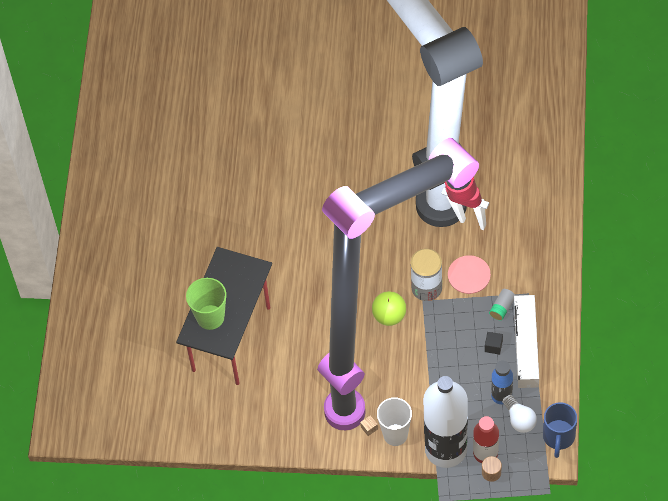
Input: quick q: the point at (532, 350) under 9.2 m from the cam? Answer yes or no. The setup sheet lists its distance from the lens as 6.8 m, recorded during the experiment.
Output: yes
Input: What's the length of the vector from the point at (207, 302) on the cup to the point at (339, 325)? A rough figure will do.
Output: As the crow flies, the point at (207, 302) on the cup to the point at (339, 325) is 0.6 m.
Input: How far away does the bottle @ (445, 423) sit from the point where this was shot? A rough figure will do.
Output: Measured from the camera, the bottle @ (445, 423) is 6.4 m away.
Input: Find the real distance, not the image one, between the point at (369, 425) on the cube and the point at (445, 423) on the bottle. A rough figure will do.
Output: A straight line from the point at (369, 425) on the cube to the point at (445, 423) on the bottle would be 0.4 m long.
